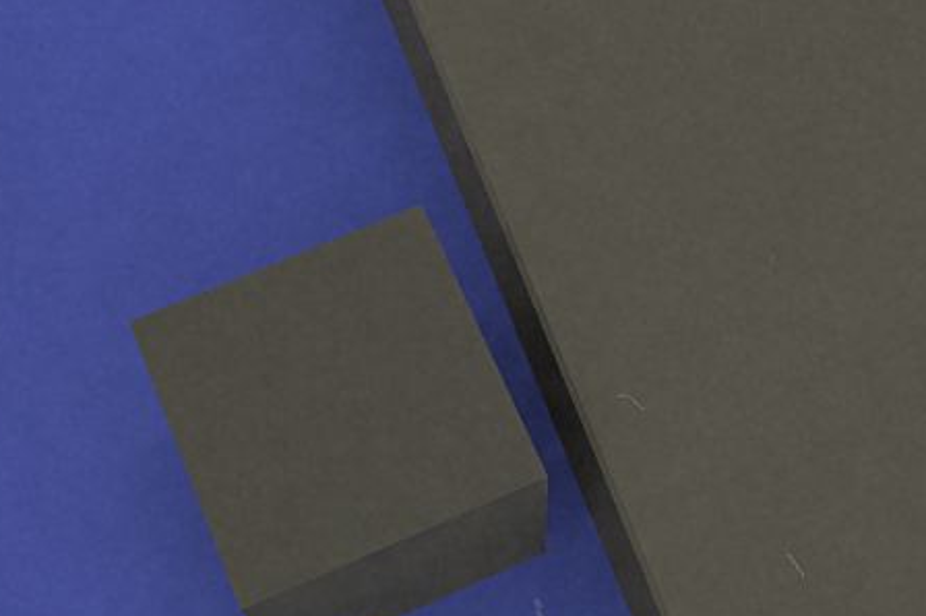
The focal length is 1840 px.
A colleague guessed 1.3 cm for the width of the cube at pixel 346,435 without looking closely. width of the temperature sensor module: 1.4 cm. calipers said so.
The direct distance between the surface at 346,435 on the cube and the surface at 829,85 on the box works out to 7.7 cm.
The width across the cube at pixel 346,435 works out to 3.6 cm.
